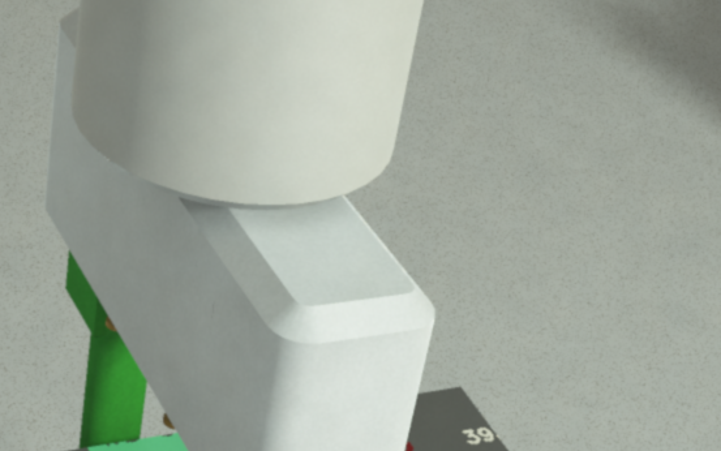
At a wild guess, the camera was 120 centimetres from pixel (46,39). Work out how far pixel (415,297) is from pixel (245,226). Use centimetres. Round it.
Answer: 3
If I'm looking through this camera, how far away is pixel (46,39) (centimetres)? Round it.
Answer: 136
